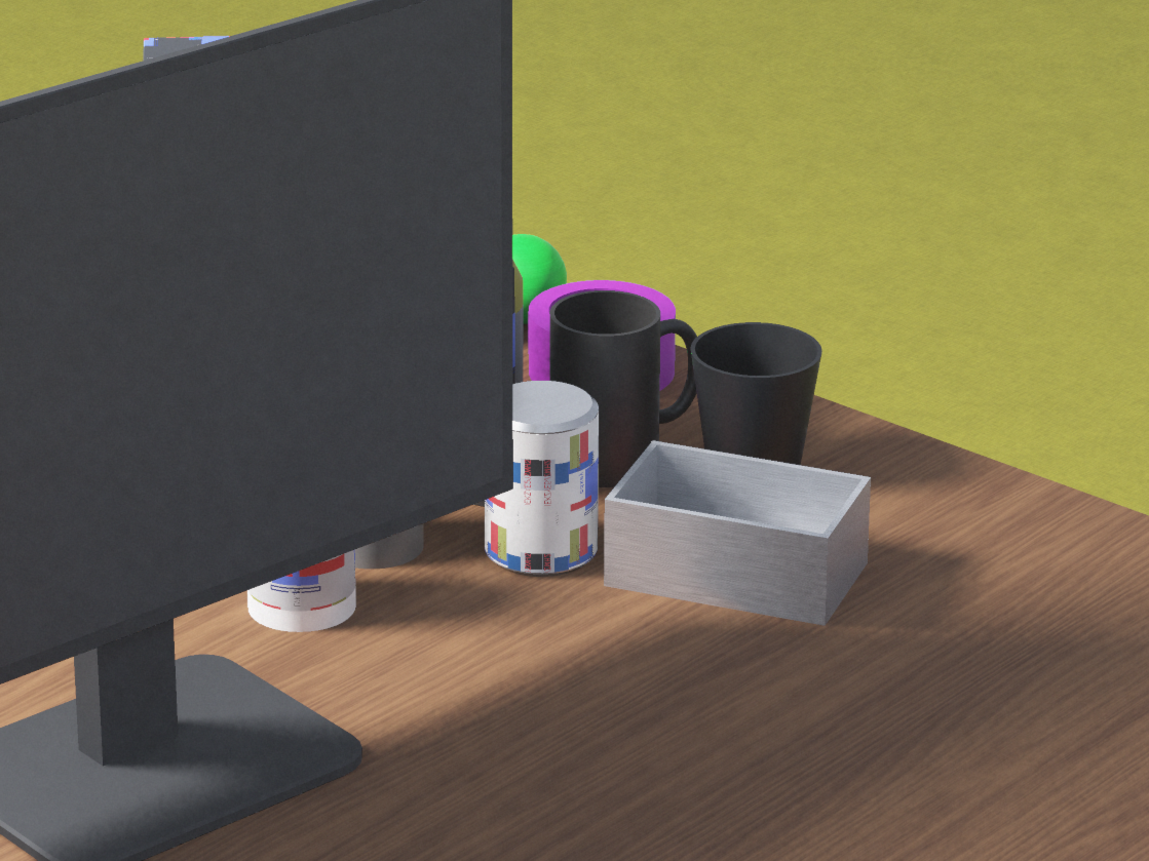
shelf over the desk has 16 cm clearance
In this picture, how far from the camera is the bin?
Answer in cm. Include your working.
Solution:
Actual size ~ 17.5 cm
Edge pixels: (605, 510), (866, 554)
Apparent size = sqrt((866 - 605)**2 + (554 - 510)**2) = 265 px
Focal length ~ 4320 px
Distance from the camera = focal length * actual size / apparent size = 4320 * 17.5 / 265 = 285.3 cm
